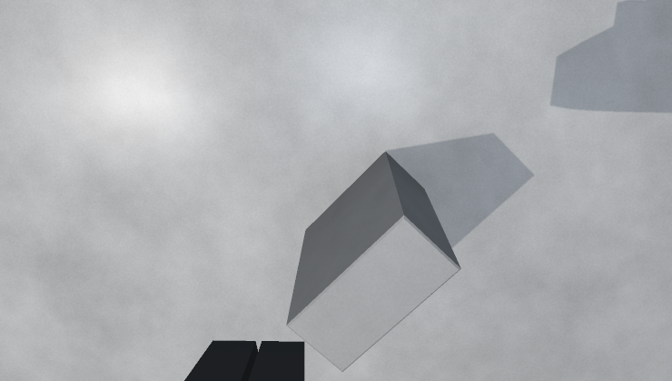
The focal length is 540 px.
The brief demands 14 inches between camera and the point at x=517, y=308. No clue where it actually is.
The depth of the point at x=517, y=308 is 12 inches.
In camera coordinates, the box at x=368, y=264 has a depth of 7.5 inches.
